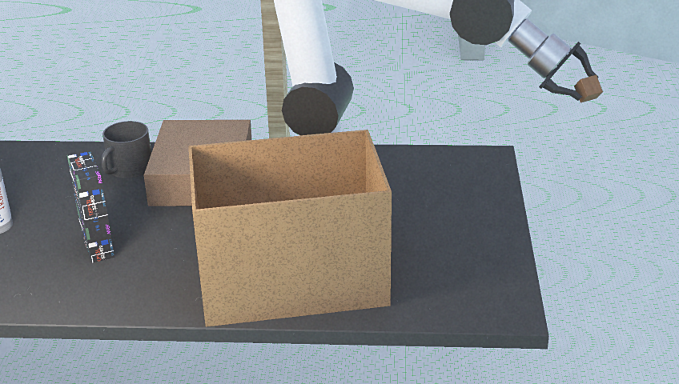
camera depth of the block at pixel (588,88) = 1.73m
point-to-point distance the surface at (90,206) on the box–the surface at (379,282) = 0.51m
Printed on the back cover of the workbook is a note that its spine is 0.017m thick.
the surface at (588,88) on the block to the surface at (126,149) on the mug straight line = 0.88m
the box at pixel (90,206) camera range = 1.72m
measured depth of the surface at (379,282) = 1.63m
